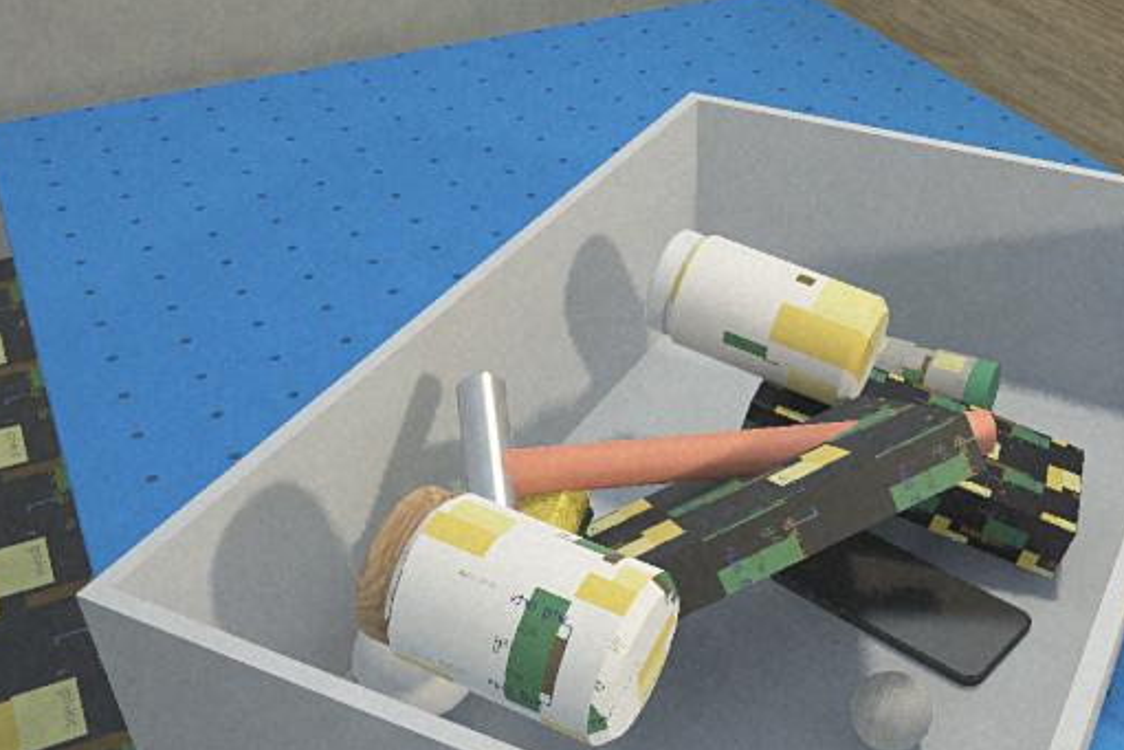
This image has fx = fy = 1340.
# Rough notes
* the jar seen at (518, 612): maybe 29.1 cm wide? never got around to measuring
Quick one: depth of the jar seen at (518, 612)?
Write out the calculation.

True size ≈ 7.5 cm
Edges: (478, 692), (551, 527)
Apparent size = √((551 - 478)² + (692 - 527)²) = 180 px
Depth = focal length · true size / apparent size = 1340 · 7.5 / 180 = 55.8 cm
